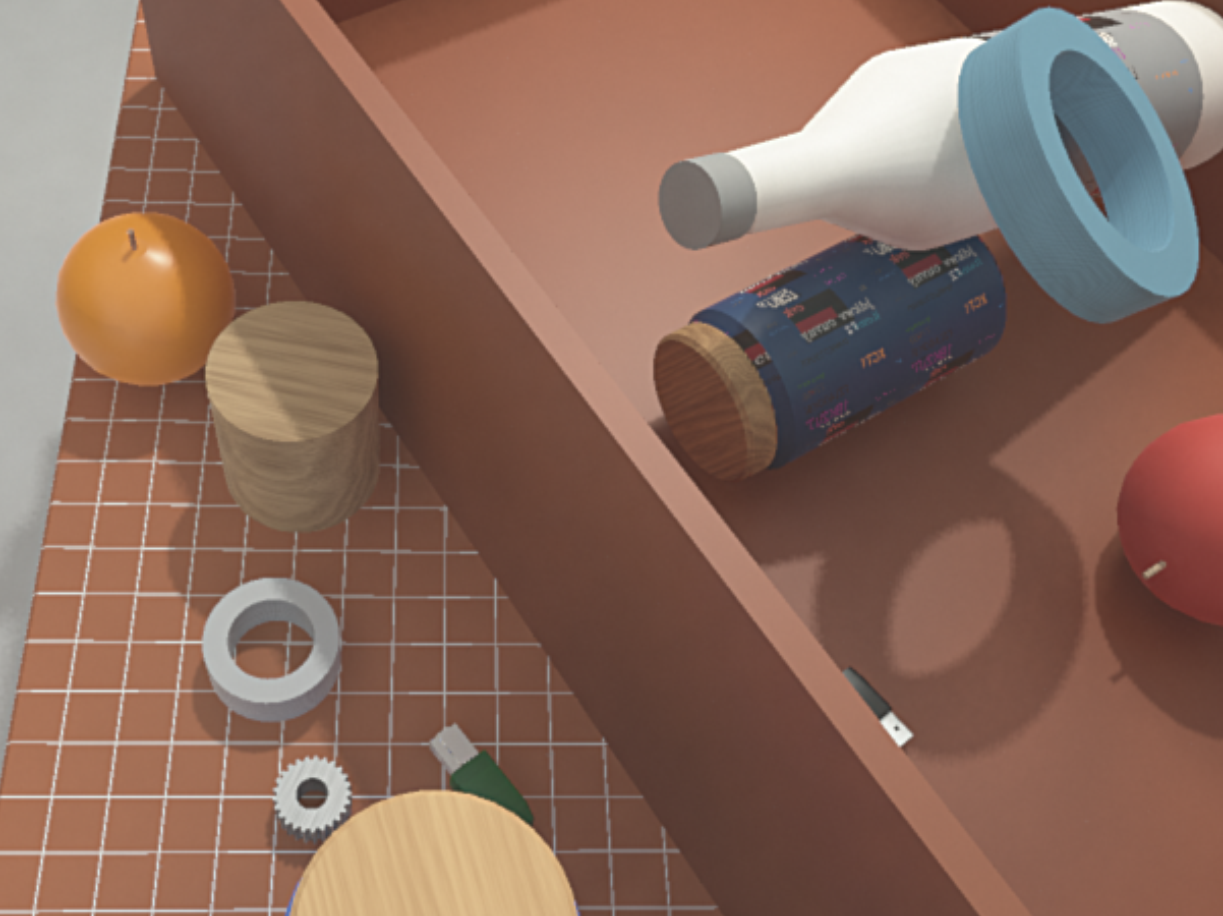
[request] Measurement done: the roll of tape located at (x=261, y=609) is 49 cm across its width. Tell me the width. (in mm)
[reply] 49 cm can't be right. It looks like about 49 mm.
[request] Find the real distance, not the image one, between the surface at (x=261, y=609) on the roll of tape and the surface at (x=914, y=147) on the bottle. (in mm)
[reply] Roughly 293 mm
